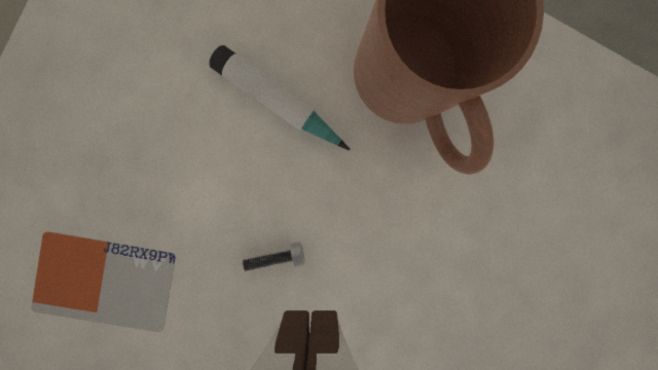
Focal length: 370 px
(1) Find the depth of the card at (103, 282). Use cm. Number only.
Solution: 24.1
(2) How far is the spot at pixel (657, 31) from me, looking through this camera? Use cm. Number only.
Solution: 58.5
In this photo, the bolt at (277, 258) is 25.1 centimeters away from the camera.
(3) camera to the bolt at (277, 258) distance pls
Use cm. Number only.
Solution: 25.1
